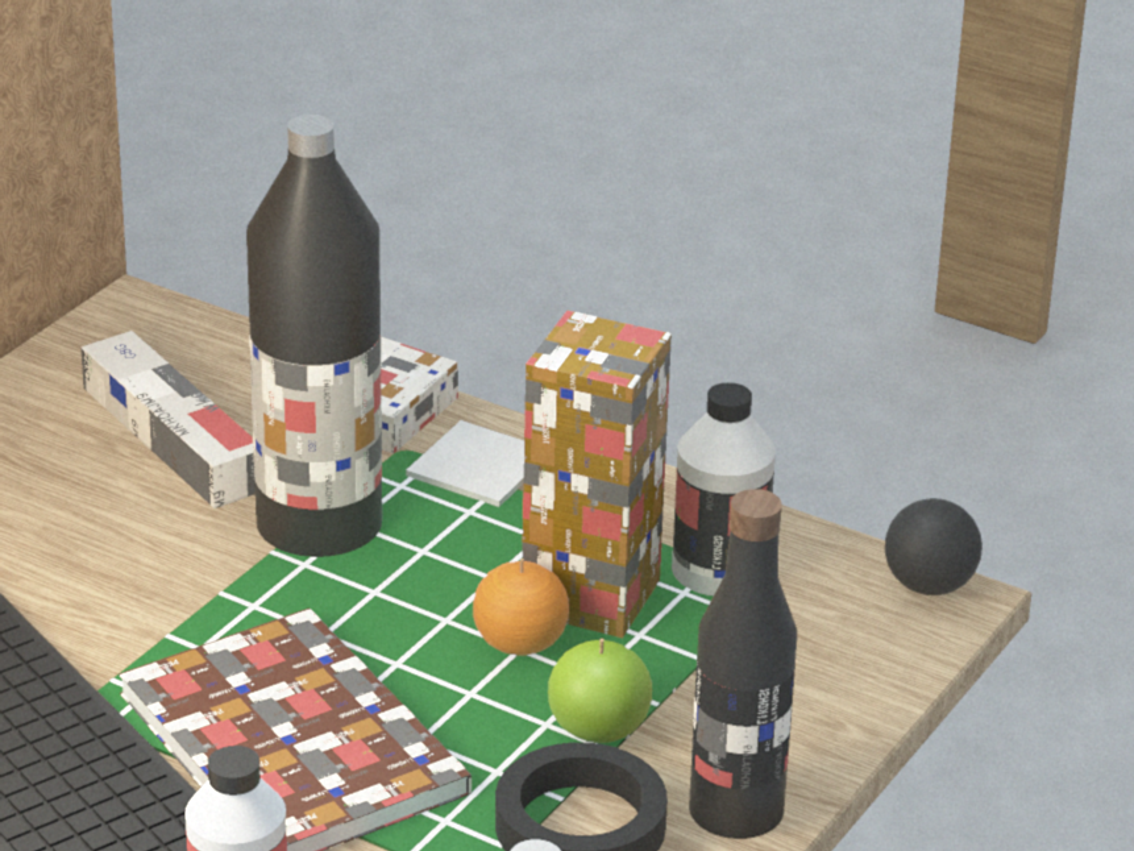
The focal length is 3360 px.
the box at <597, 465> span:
0.7 ft.
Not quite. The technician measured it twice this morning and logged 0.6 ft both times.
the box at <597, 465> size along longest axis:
0.6 ft.
